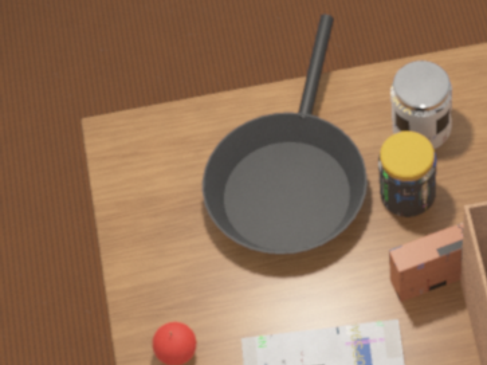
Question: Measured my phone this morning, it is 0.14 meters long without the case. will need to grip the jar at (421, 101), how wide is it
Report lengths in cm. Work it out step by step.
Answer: Distance ≈ 215.5 cm
Opposite edges: (392, 104), (451, 104)
Apparent span = 451 − 392 = 59 px
Focal length ≈ 1480 px
Physical span = distance × apparent span ÷ focal length = 215.5 × 59 ÷ 1480 = 8.6 cm
